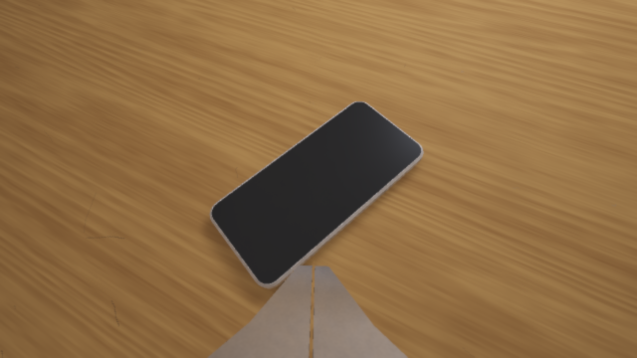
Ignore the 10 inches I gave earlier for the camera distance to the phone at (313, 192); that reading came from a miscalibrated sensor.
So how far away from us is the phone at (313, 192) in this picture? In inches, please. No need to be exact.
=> 8 inches.
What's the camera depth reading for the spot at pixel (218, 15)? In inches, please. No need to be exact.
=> 13 inches.
